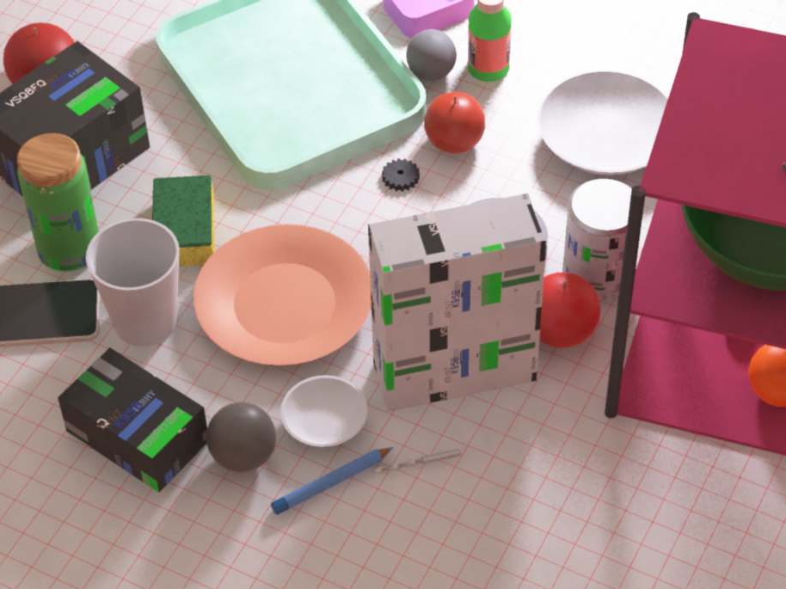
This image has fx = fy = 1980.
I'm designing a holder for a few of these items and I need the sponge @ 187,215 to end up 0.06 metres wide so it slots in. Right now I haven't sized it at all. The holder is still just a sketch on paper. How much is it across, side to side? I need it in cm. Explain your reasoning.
Distance ≈ 204.5 cm
Edges: (153, 220), (213, 220)
Size in pixels = 213 − 153 = 60 px
True size = distance × size in pixels ÷ focal length = 204.5 × 60 ÷ 1980 = 6.2 cm
